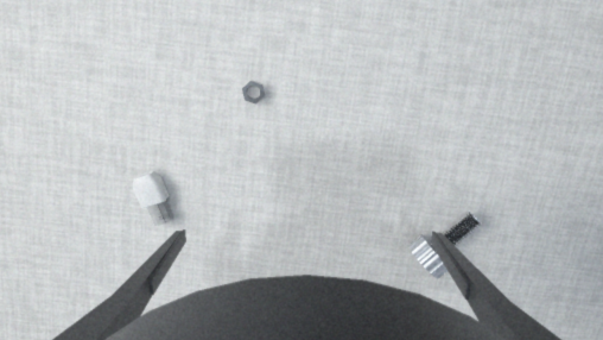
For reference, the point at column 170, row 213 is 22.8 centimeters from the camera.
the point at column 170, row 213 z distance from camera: 22.8 centimeters
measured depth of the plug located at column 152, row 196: 21.9 centimeters
